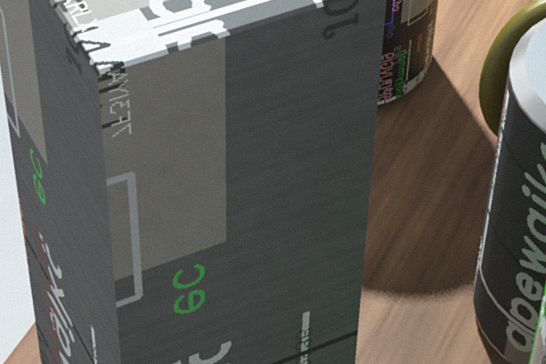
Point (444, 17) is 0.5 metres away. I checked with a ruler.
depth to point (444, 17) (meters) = 0.5
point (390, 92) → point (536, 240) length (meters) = 0.11
